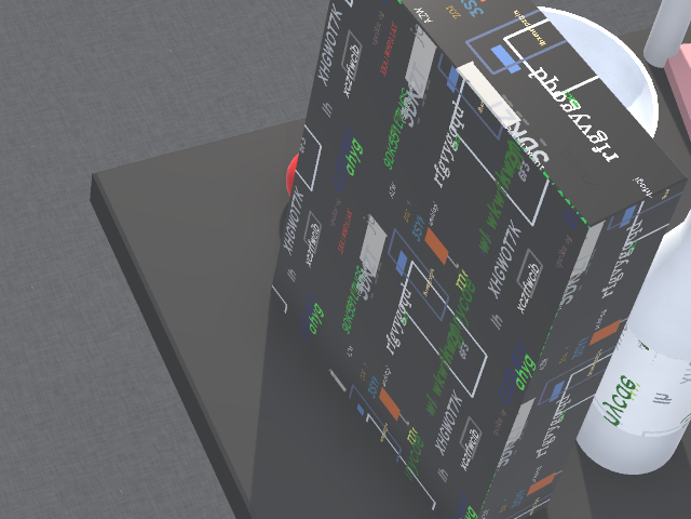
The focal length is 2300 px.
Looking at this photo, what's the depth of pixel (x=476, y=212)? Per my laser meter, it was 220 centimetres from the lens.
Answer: 220 centimetres
